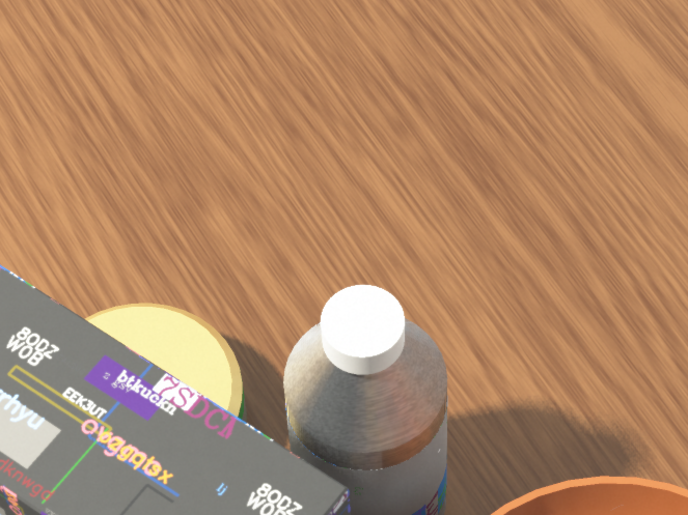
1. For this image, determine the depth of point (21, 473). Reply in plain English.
The distance between the lens and point (21, 473) is 77.5 centimetres.
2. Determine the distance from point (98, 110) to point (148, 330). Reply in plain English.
Going straight from point (98, 110) to point (148, 330) covers 14.4 centimetres.
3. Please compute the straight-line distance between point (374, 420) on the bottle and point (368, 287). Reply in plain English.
The vector from point (374, 420) on the bottle to point (368, 287) has a length of 4.9 centimetres.
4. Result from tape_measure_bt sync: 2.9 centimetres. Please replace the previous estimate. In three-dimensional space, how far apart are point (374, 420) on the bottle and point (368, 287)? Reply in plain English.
A string stretched from point (374, 420) on the bottle to point (368, 287) would measure 2.9 centimetres.
